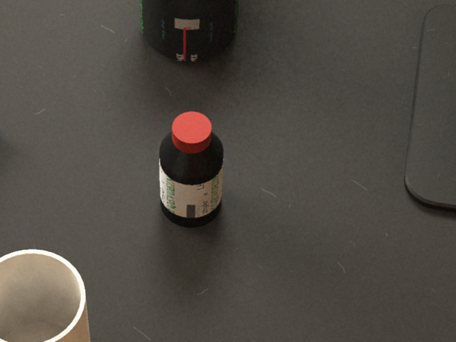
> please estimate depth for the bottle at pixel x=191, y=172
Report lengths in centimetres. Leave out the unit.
108.3
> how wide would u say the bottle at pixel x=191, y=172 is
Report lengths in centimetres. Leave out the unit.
4.9
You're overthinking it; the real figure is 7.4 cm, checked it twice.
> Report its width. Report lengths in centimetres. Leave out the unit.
7.4
